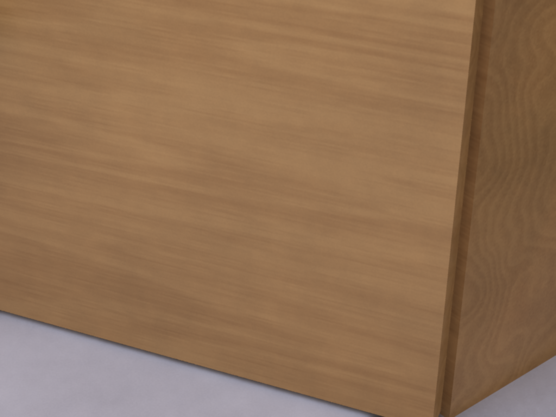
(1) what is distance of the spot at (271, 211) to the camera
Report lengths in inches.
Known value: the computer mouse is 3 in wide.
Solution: I'd estimate 21 in.
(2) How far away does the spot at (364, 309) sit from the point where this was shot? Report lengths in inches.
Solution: 21 in or so.
